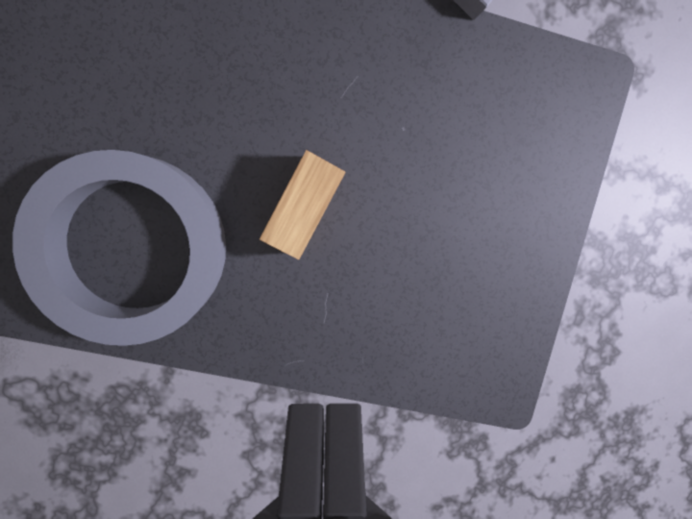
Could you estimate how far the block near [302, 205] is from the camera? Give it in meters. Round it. 0.24
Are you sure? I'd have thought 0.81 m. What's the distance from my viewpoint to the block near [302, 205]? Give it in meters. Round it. 0.24
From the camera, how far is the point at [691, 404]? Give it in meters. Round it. 0.32
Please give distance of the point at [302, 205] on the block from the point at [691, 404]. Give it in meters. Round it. 0.31
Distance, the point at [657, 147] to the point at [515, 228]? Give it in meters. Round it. 0.11
